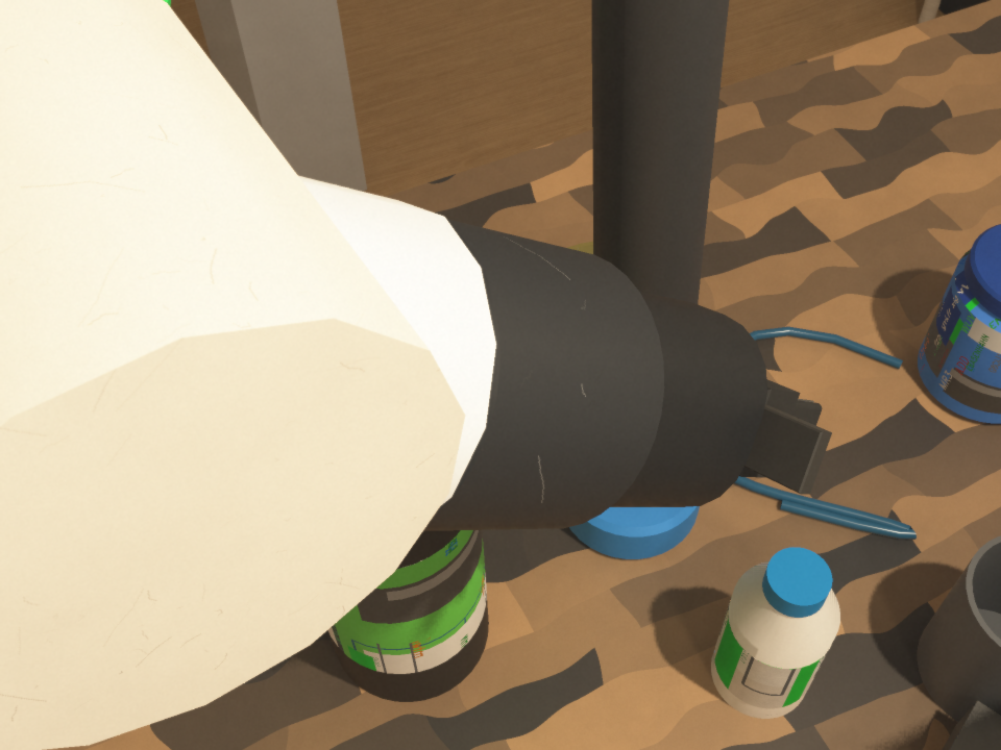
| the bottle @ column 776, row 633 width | 0.05 m |
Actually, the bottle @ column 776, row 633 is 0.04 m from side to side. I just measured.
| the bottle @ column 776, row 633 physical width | 0.04 m |
